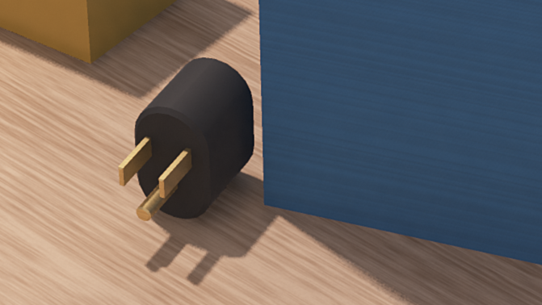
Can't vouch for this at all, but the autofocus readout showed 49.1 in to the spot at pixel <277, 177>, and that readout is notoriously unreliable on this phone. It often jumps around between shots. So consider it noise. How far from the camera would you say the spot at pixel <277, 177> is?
32.3 in
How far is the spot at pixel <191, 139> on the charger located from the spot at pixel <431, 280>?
3 in
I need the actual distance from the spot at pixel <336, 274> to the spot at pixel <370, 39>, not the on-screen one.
2.7 in
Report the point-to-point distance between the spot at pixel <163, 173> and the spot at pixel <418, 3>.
3.4 in
